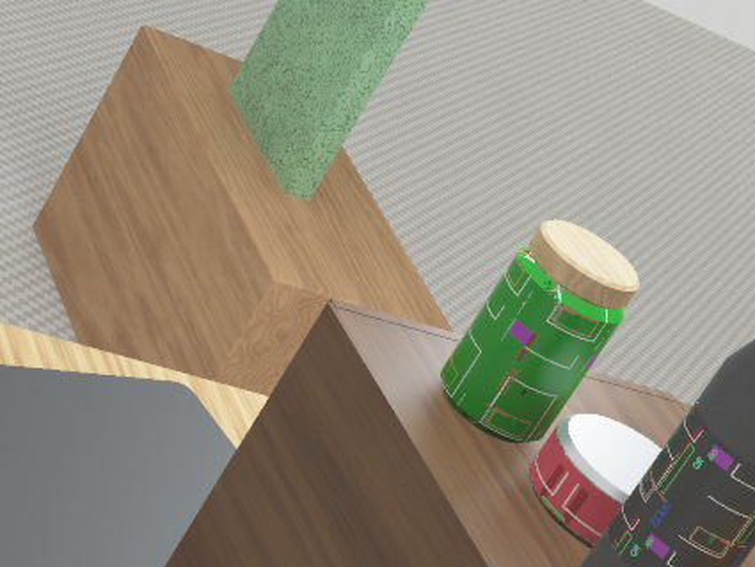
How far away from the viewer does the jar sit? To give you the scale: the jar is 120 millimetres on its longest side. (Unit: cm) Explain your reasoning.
Actual size = 12.0 cm (as stated)
Opposite edges: (476, 427), (601, 239)
Size in pixels = sqrt((601 - 476)^2 + (427 - 239)^2) = 226 px
Focal length: about 2310 px
Depth = focal length * actual size / size in pixels = 2310 * 12.0 / 226 = 122.7 cm
